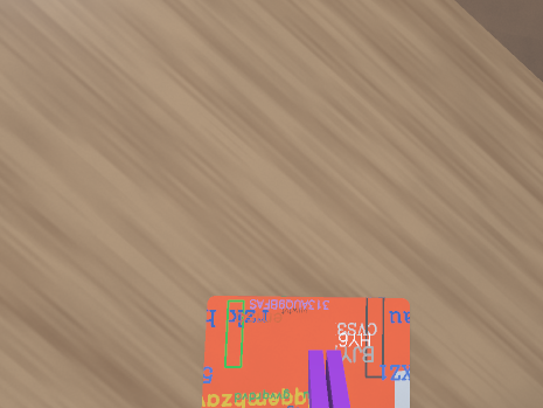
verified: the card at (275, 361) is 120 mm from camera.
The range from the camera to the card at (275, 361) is 120 mm.
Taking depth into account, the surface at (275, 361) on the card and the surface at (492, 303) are 73 mm apart.
